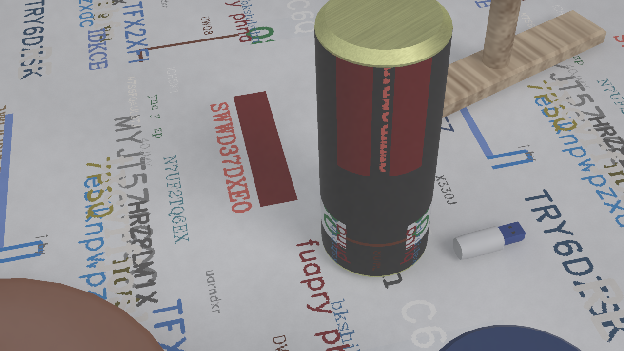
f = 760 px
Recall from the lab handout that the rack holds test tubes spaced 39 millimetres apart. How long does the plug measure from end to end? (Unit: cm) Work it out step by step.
Depth ≈ 37.5 cm
Edges: (453, 250), (524, 230)
Span in the image = sqrt((524 - 453)^2 + (250 - 230)^2) = 74 px
True span = depth * span in the image / focal length = 37.5 * 74 / 760 = 3.7 cm
